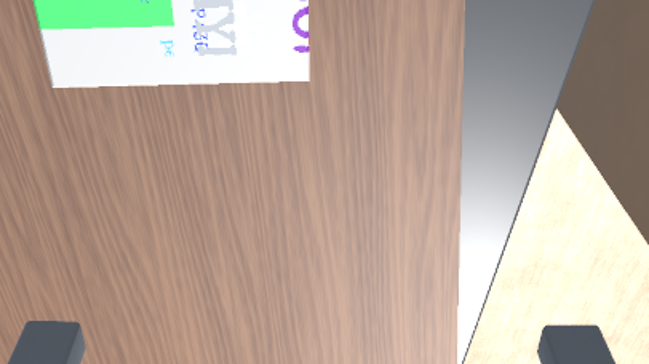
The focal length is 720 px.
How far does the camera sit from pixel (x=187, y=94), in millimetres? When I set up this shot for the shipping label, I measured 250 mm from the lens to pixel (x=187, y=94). 250 mm
